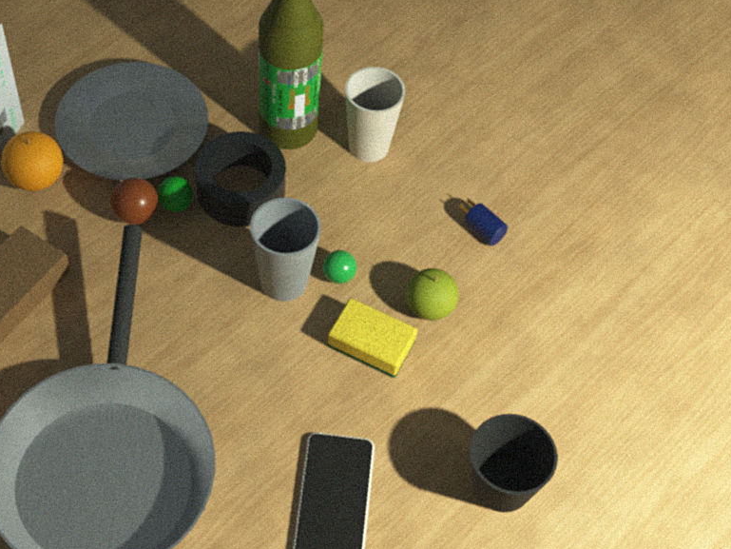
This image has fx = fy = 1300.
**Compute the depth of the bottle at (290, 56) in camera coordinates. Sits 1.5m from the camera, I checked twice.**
1.5m.

